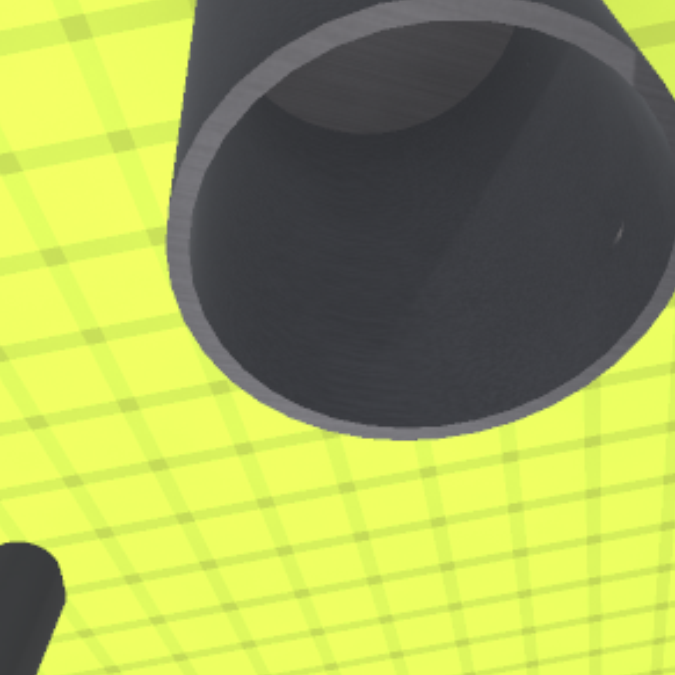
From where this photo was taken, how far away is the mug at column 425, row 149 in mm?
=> Around 211 mm
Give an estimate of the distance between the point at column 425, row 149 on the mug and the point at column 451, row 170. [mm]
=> Around 13 mm
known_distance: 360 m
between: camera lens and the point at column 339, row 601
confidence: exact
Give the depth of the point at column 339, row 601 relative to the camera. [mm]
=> That 360 m doesn't fit this picture. I'd estimate 359 mm.
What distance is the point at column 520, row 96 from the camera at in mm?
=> Around 194 mm
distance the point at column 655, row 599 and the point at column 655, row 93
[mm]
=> Around 313 mm
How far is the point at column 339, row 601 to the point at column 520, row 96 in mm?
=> Around 229 mm
